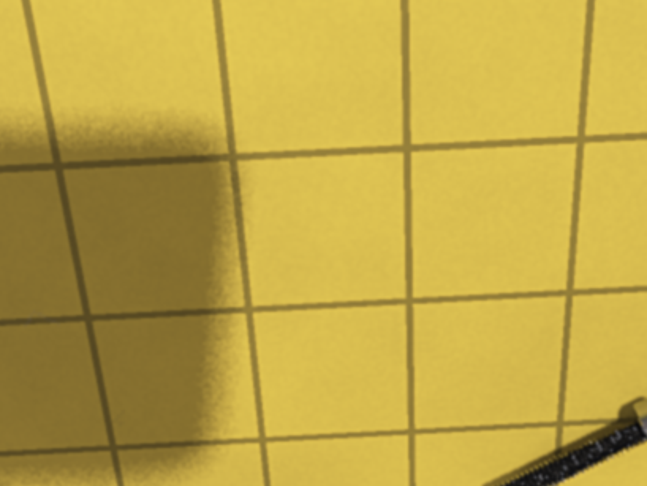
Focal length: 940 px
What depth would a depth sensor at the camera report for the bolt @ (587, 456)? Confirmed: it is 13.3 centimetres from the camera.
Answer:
13.3 centimetres
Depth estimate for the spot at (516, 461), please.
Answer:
Approx. 13.9 centimetres
